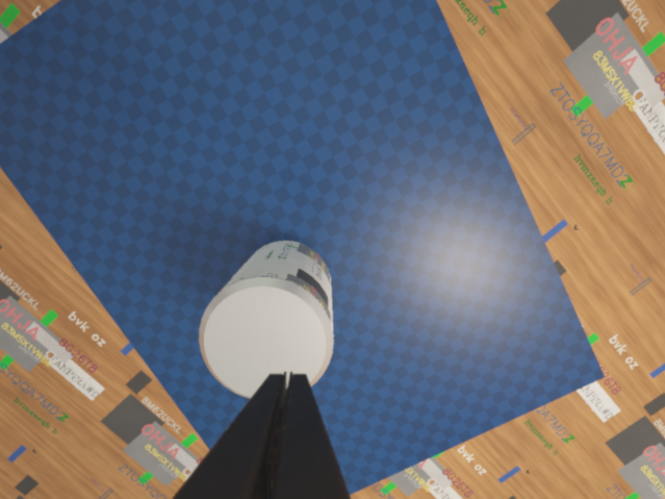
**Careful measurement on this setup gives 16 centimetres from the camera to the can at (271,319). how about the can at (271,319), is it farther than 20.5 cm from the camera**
nope

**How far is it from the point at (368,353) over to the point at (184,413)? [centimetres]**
It comes to 15.6 cm.

